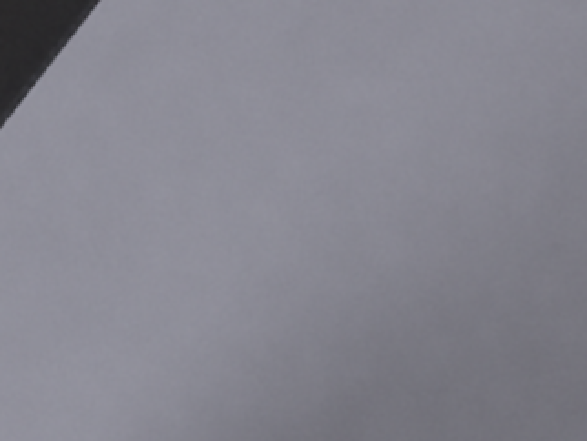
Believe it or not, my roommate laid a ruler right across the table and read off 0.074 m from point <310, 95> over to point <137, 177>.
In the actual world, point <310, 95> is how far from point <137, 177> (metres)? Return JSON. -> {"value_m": 0.074}
